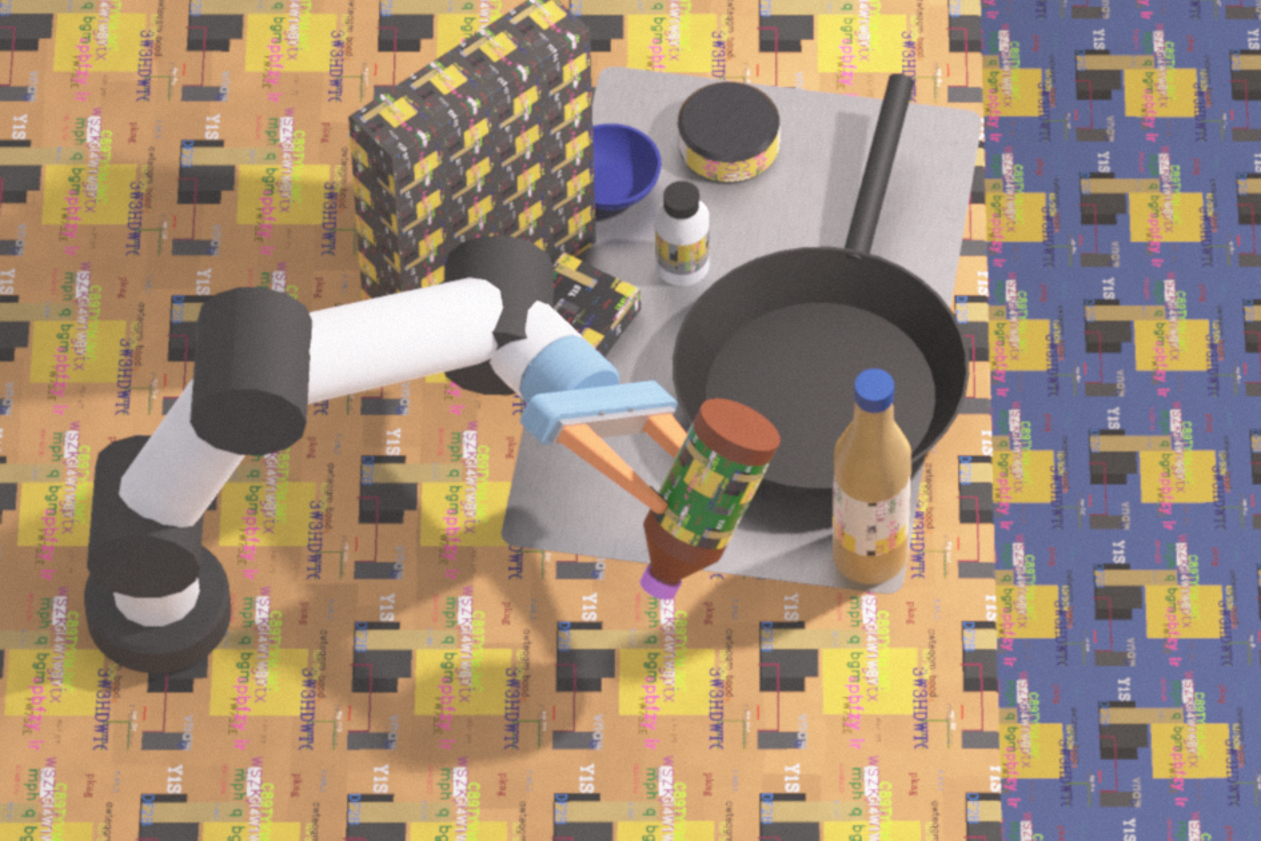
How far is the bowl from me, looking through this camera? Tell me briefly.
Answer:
5.68 m, roughly.
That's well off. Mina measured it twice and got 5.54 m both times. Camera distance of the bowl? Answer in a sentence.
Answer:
I'll go with the given 5.54 m.
